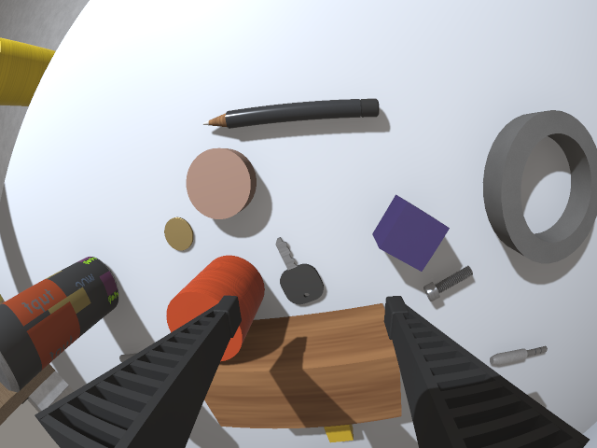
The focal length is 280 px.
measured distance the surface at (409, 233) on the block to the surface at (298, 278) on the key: 7.9 centimetres
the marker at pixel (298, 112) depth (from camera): 15.5 centimetres
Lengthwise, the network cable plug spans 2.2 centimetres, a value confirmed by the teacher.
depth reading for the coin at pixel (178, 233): 19.2 centimetres
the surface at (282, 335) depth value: 17.7 centimetres
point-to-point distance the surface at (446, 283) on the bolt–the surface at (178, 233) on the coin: 19 centimetres
